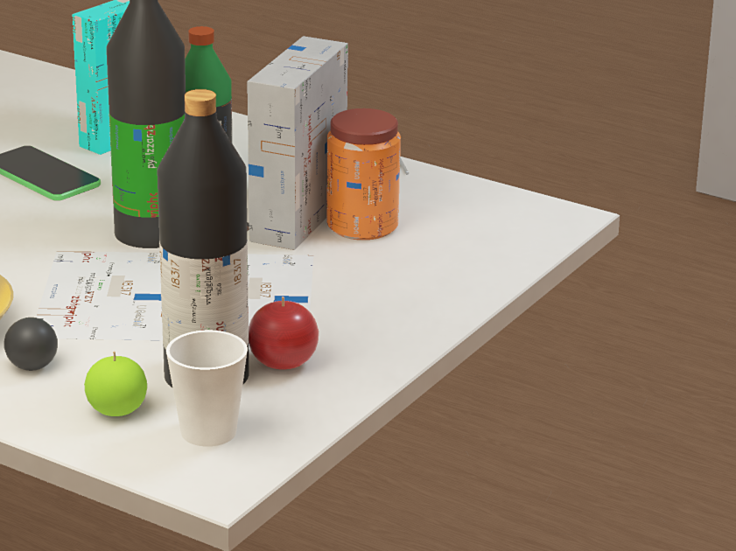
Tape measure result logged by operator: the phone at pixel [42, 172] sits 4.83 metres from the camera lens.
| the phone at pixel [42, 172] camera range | 4.83 metres |
